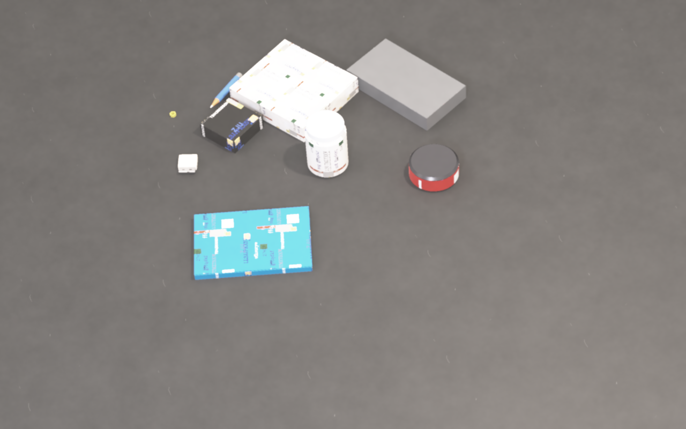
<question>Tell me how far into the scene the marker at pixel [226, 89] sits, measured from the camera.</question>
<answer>The marker at pixel [226, 89] is at a depth of 323 cm.</answer>
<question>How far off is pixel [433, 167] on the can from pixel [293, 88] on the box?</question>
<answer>The segment joining pixel [293, 88] on the box and pixel [433, 167] on the can has a length of 31 cm.</answer>
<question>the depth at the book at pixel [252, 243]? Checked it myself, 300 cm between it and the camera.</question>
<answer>The distance from the camera to the book at pixel [252, 243] is 300 cm.</answer>
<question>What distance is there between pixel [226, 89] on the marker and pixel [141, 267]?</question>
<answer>Measured in 3D, the distance from pixel [226, 89] on the marker to pixel [141, 267] is 42 cm.</answer>
